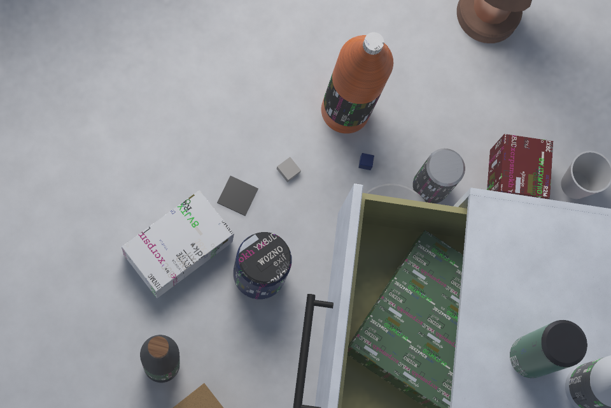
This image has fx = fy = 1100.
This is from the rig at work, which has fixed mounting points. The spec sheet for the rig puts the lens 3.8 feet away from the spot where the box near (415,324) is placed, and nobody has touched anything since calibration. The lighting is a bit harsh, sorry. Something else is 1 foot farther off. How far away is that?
Going by the figure you gave, it's 4.8 feet.
